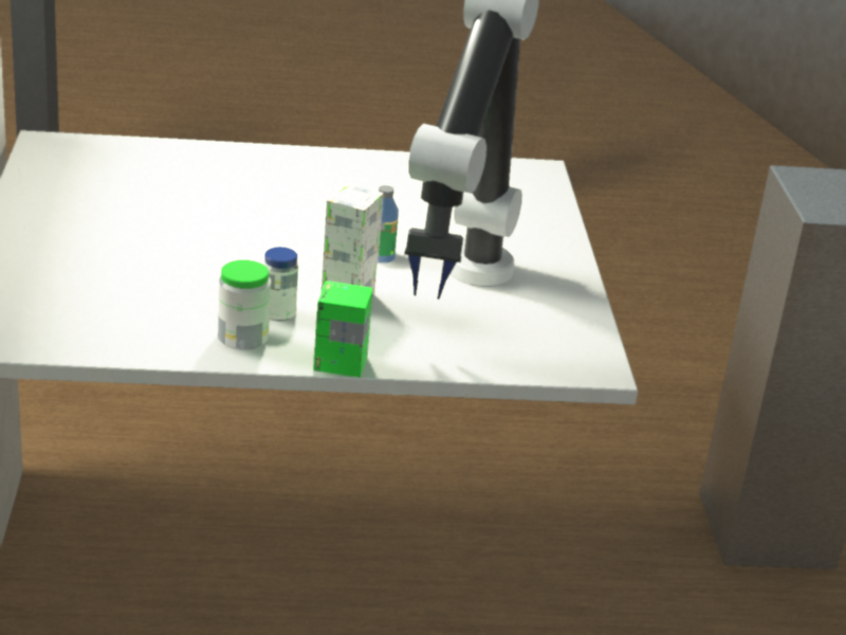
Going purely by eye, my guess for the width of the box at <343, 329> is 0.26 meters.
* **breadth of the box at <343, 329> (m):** 0.09
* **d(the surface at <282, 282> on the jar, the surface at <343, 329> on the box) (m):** 0.19
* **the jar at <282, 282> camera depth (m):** 2.62
